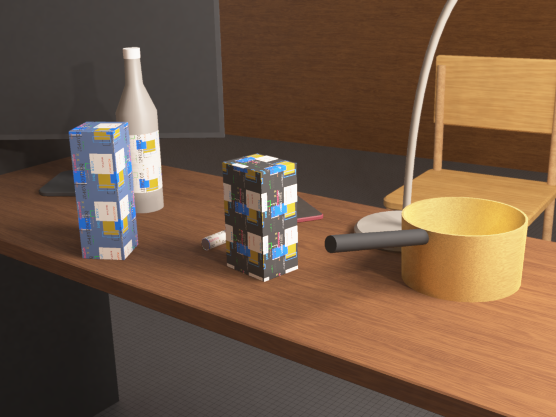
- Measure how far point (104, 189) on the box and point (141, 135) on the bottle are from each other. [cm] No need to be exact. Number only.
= 24
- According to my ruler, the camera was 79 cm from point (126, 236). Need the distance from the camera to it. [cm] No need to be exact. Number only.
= 79
